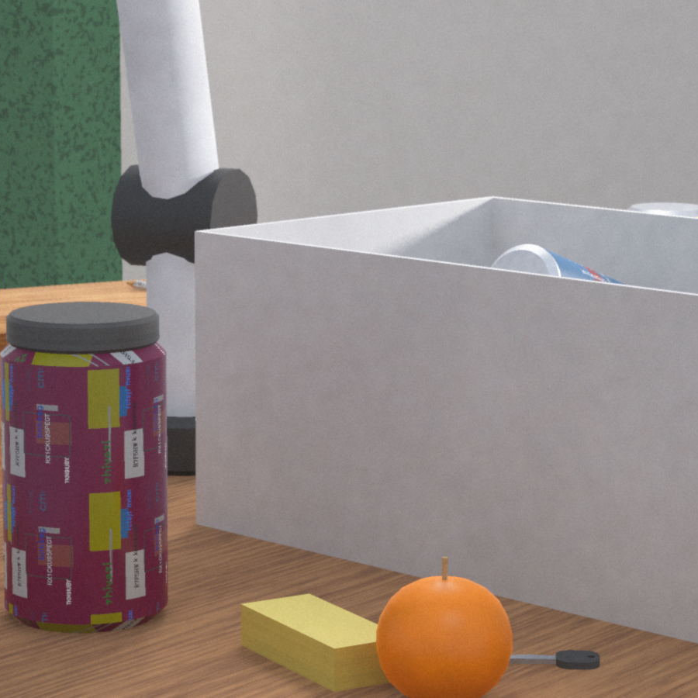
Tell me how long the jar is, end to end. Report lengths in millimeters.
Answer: 164 mm
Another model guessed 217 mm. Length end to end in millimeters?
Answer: 164 mm
